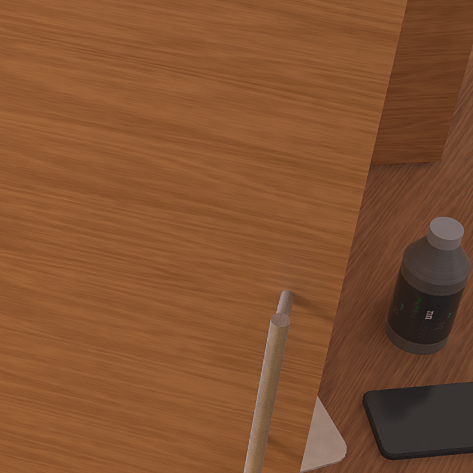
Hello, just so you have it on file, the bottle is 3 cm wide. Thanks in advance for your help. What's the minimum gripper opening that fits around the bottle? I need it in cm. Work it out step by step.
Physical size ≈ 3.0 cm (from the question)
Answer: 3.0 cm
